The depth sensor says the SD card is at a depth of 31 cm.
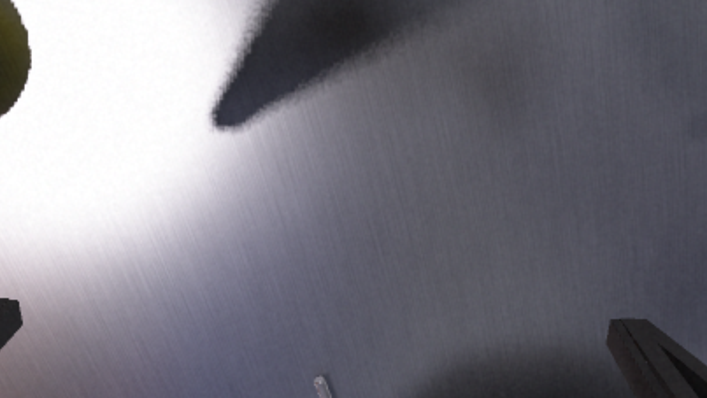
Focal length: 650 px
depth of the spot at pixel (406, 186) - 17.7 cm
